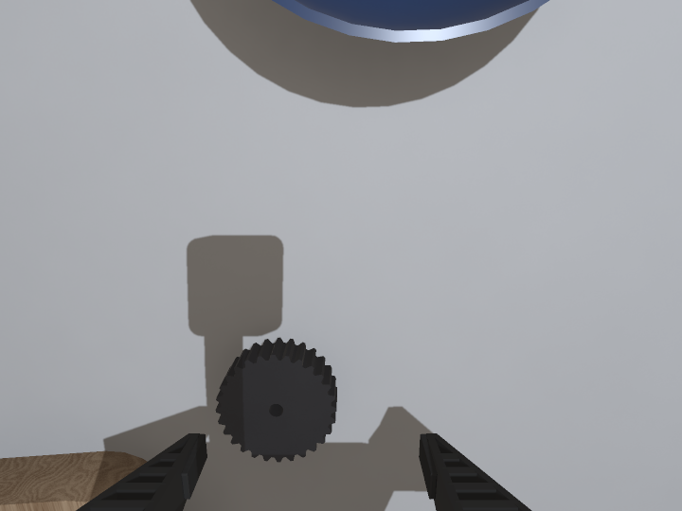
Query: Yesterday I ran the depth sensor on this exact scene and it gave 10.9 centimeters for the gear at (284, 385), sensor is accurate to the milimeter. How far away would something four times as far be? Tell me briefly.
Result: That would be 43.6 centimeters.
